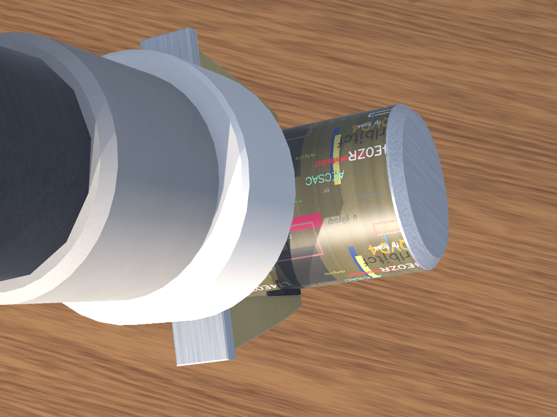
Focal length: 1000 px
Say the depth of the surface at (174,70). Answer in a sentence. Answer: The distance between the lens and the surface at (174,70) is 29.7 cm.
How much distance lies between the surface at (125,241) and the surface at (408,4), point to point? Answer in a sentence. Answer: Going straight from the surface at (125,241) to the surface at (408,4) covers 40.3 cm.
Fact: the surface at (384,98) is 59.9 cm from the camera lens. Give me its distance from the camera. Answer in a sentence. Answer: The camera sees the surface at (384,98) at a depth of 59.9 cm.
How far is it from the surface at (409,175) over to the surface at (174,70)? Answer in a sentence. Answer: From the surface at (409,175) to the surface at (174,70) it is 11.2 cm.
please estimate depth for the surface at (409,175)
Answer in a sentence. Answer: The camera is separated from the surface at (409,175) by 36.9 cm.
